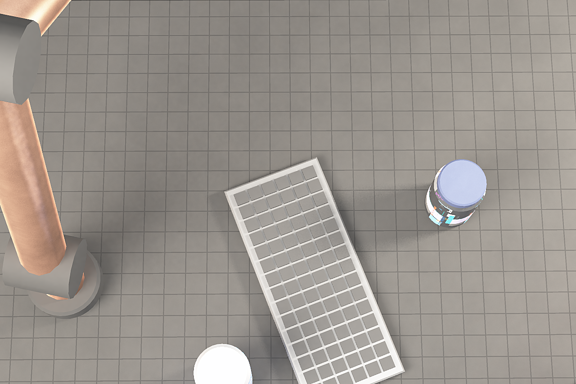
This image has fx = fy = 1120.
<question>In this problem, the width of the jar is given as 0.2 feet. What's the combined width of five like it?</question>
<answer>1 foot.</answer>
